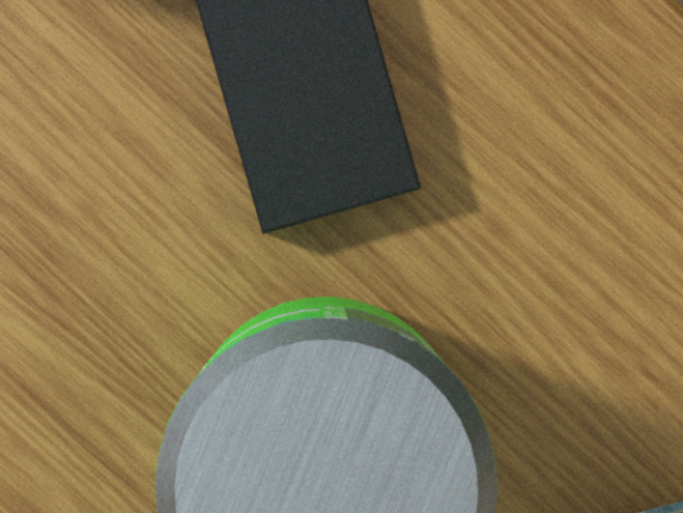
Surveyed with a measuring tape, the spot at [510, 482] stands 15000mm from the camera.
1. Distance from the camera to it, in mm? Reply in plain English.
15000mm can't be right. It looks like about 547mm.
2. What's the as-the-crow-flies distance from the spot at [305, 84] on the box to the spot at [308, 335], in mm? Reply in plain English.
Around 114mm.
